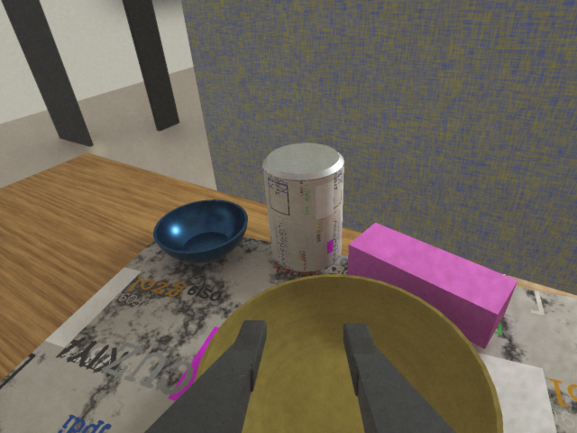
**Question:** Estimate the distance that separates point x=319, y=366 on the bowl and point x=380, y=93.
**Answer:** 51.4 centimeters

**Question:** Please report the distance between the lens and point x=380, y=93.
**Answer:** 64.2 centimeters

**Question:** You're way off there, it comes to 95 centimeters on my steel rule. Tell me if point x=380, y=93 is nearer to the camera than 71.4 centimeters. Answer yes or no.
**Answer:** no

